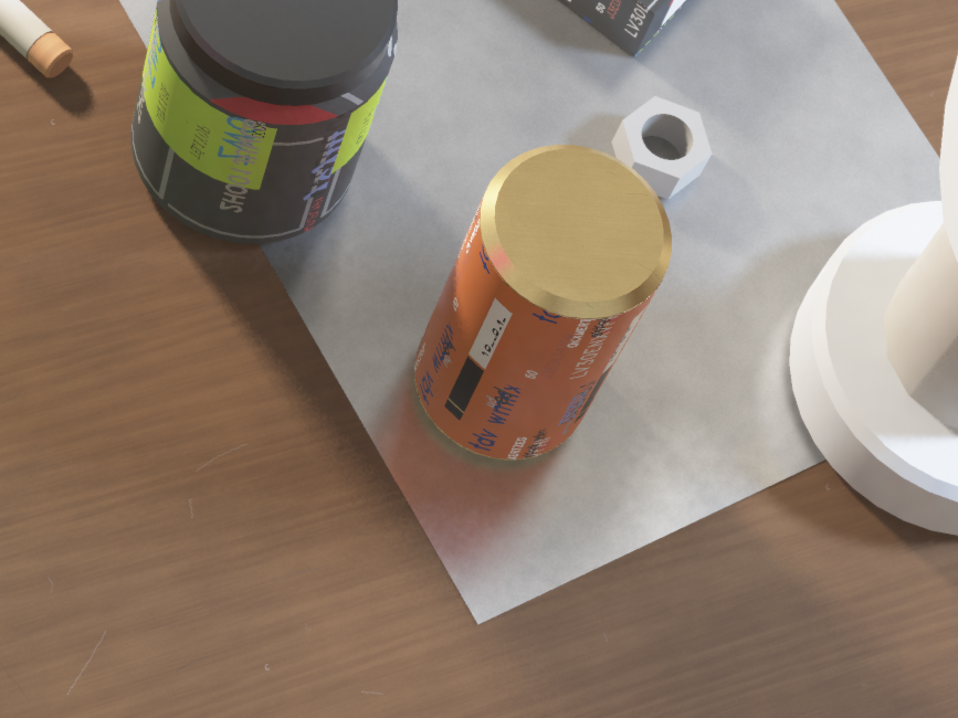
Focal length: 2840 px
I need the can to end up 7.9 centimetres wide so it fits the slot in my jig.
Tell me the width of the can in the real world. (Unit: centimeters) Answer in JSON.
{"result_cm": 6.4}
